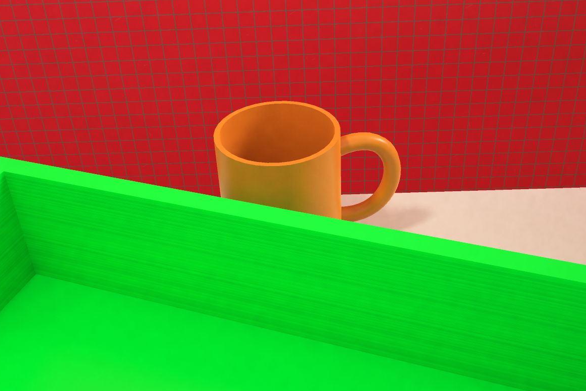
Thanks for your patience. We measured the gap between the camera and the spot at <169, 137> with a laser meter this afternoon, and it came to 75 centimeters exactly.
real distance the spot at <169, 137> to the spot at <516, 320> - 48 centimeters.
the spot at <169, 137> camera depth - 75 centimeters.
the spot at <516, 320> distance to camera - 34 centimeters.
